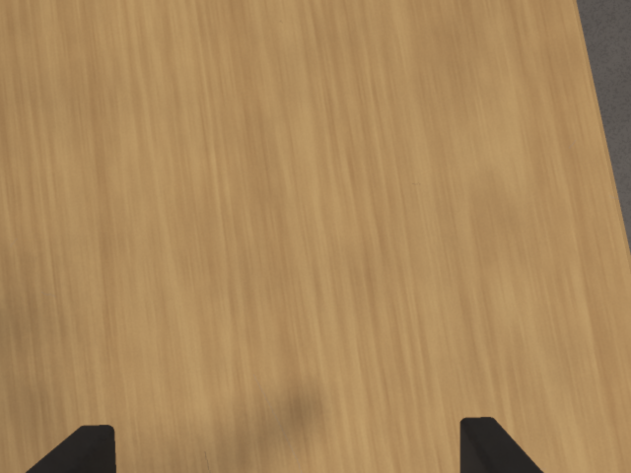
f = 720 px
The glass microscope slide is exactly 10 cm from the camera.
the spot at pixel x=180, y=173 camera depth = 28 cm
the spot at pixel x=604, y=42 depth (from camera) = 110 cm
